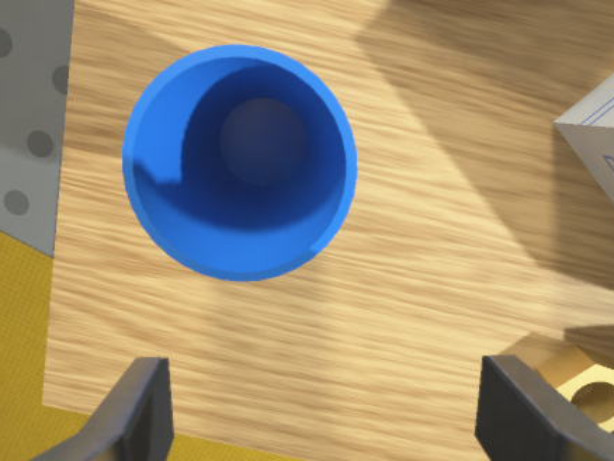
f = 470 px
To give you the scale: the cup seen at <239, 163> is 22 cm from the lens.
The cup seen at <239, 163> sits 22 cm from the camera.
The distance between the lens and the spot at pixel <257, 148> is 22 cm.
